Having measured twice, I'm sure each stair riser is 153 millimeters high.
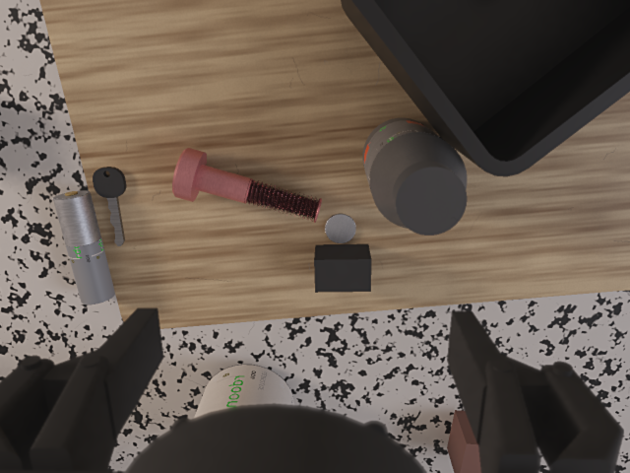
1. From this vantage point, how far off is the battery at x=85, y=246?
approximately 320 millimeters
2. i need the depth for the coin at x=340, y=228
approximately 329 millimeters
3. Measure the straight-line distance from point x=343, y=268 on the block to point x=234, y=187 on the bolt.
approximately 81 millimeters
